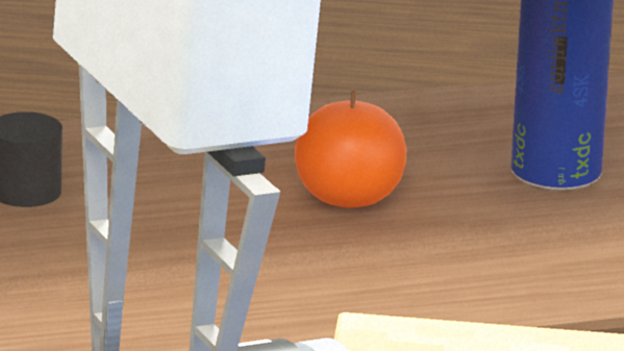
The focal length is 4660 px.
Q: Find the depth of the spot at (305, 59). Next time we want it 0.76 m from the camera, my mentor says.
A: roughly 1.47 m
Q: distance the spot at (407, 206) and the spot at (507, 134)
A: roughly 0.12 m
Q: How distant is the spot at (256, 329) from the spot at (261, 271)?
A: roughly 0.07 m
